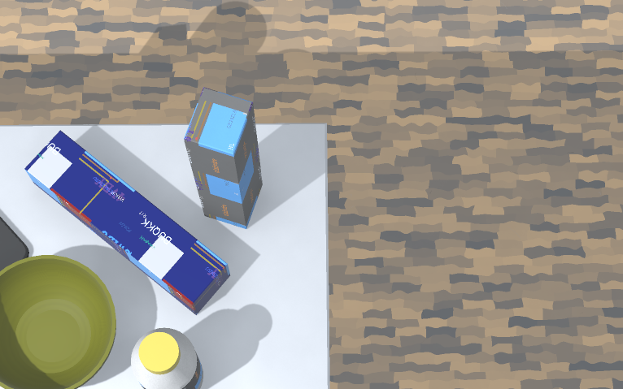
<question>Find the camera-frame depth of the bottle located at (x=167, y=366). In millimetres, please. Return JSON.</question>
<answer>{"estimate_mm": 975}</answer>
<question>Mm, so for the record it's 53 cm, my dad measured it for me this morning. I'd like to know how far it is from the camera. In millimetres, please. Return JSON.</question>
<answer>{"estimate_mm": 530}</answer>
